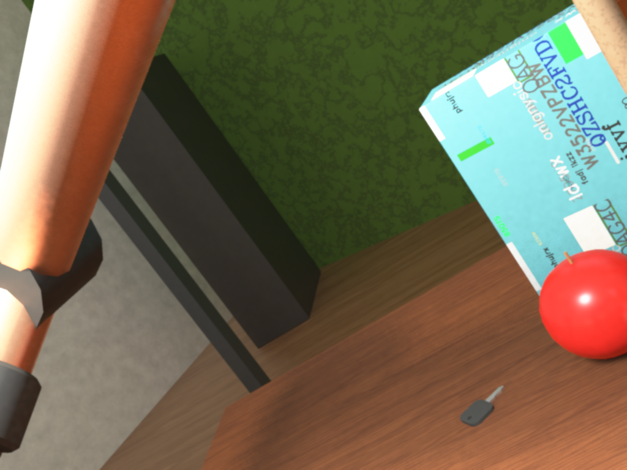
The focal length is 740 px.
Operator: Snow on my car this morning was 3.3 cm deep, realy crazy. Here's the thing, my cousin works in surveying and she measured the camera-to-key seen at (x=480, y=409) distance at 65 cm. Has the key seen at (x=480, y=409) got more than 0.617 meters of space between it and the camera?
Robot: Yes.
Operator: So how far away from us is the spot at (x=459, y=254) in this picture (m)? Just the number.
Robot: 3.172
